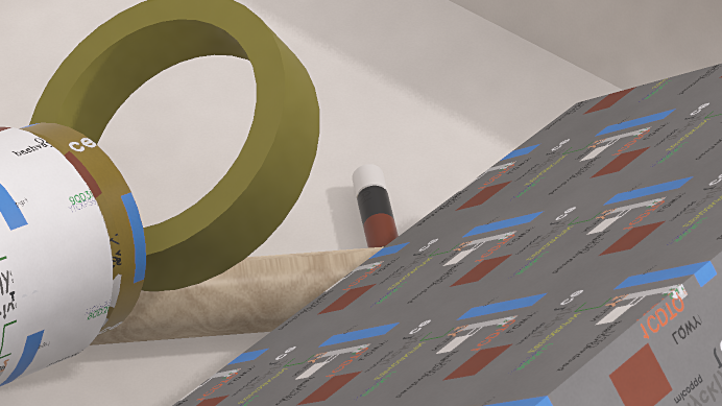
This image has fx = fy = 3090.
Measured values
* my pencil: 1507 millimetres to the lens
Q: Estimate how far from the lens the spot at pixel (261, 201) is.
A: 963 millimetres
